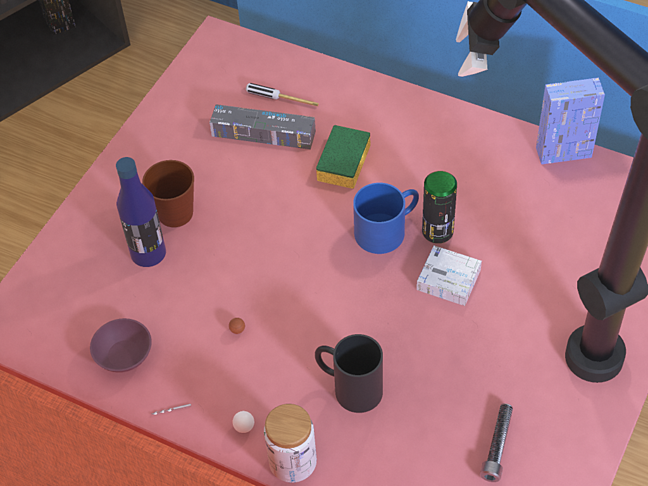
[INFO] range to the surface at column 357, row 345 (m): 1.89
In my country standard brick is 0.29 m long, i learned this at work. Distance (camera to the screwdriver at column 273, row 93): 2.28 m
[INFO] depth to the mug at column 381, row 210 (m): 2.12
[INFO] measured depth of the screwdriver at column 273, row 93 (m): 2.28
